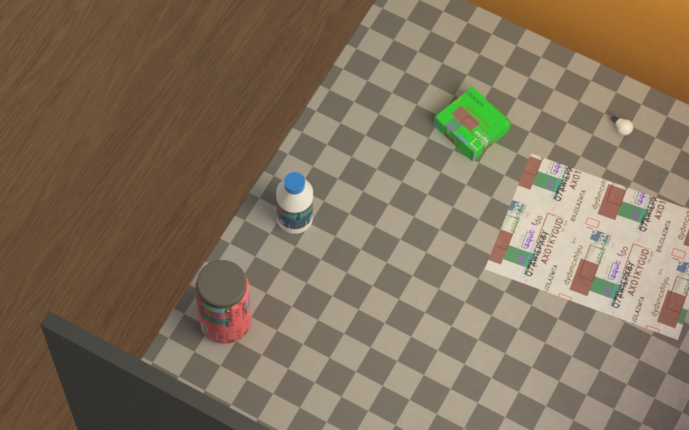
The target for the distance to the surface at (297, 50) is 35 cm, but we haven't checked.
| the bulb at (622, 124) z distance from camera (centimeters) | 259 |
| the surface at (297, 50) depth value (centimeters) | 369 |
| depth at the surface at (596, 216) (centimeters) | 254 |
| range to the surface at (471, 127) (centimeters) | 257 |
